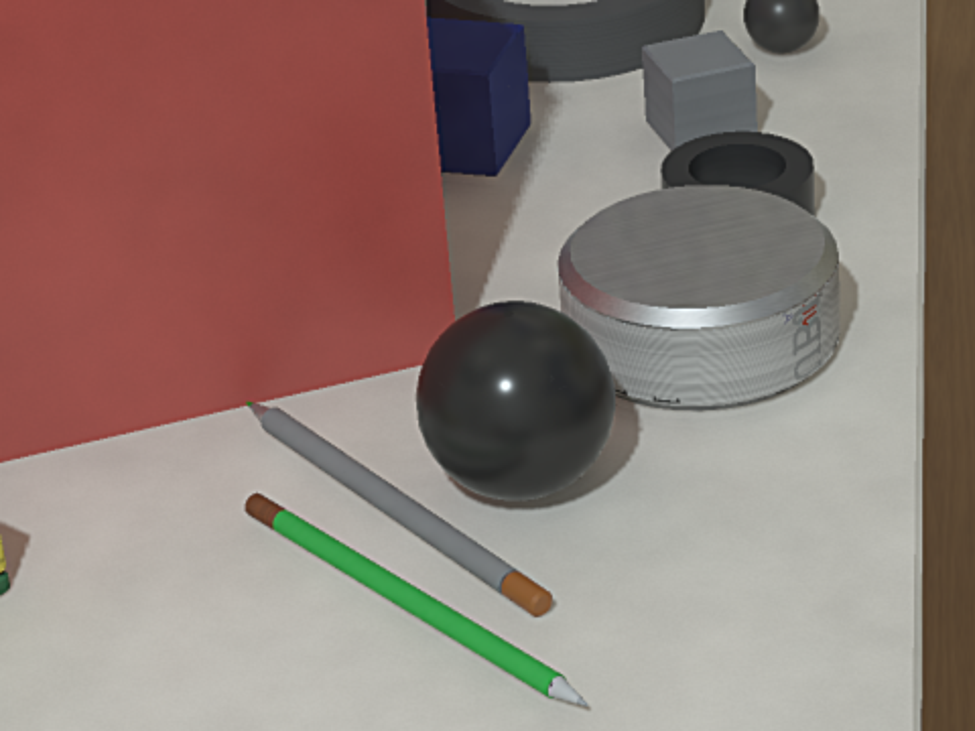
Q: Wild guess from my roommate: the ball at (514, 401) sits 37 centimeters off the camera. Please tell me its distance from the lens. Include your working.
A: True size ≈ 5.6 cm
Edges: (444, 471), (585, 330)
Size in pixels = √((585 − 444)² + (471 − 330)²) = 199 px
Focal length ≈ 3240 px
Depth = focal length × true size / size in pixels = 3240 × 5.6 / 199 = 91.2 cm
